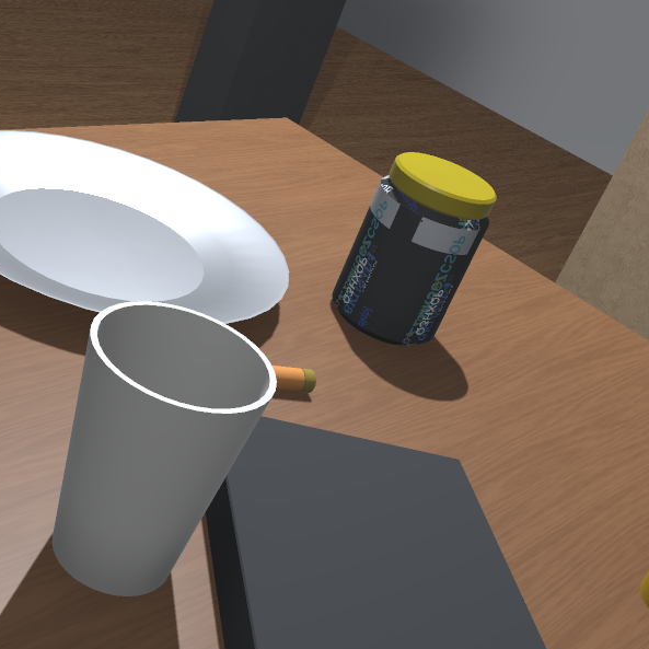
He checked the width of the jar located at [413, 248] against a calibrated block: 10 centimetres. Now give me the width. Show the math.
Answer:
Real span = 10.0 cm (given)
So the width is 10.0 cm.
